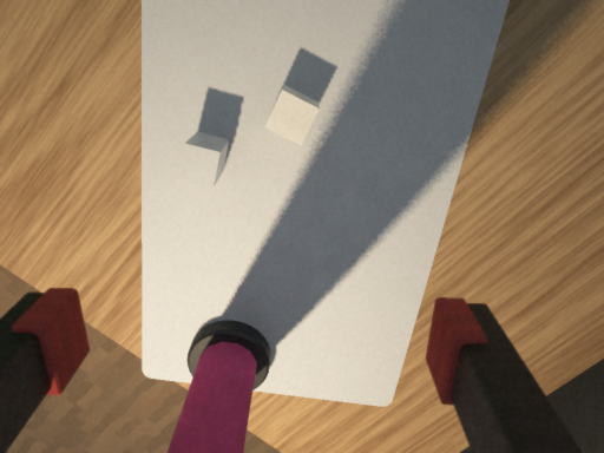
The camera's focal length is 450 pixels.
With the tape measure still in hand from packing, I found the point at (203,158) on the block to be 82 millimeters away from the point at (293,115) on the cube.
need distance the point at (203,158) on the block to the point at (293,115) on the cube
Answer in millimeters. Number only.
82
